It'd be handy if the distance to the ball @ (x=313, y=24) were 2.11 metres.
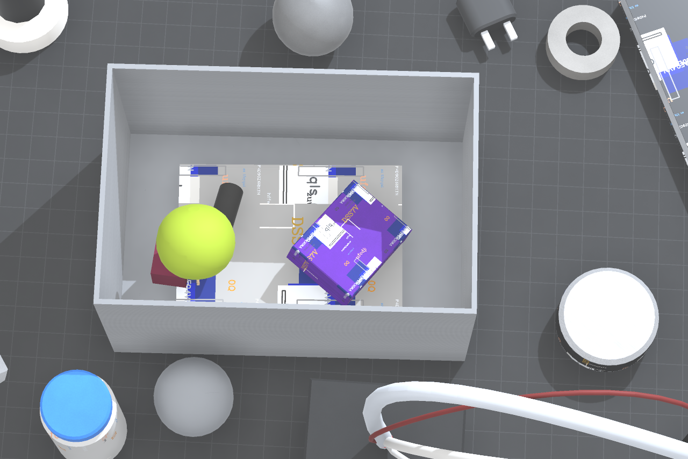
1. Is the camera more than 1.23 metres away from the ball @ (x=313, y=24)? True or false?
true
